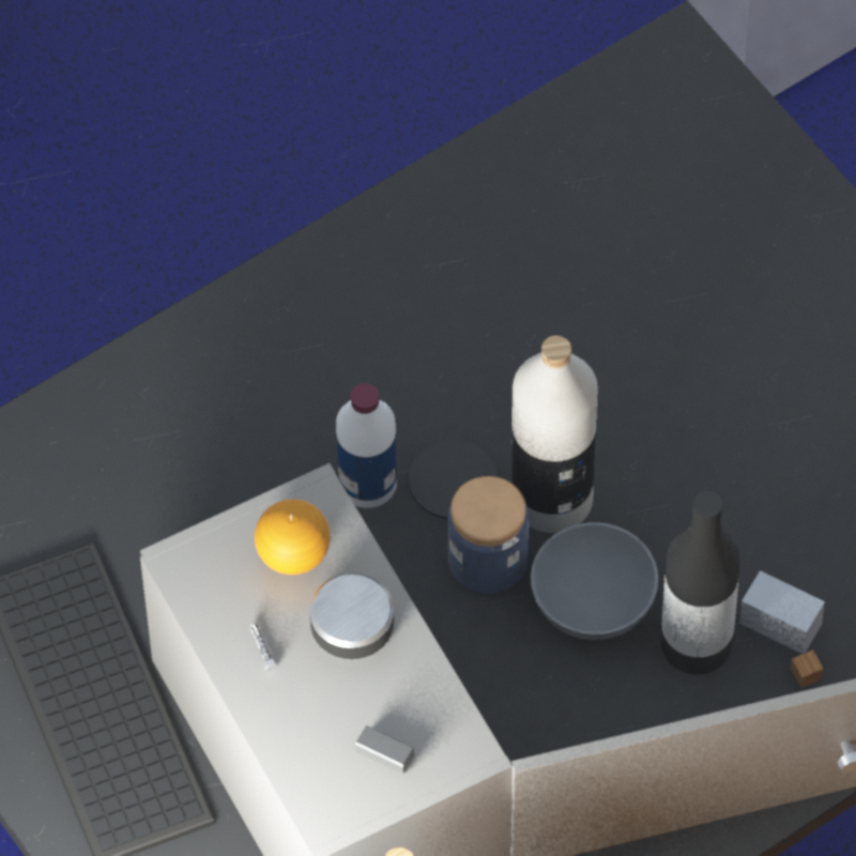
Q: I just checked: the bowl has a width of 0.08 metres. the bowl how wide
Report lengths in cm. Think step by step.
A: Physical size ≈ 8.0 cm (from the question)
There's nothing to calculate: the width is 8.0 cm.
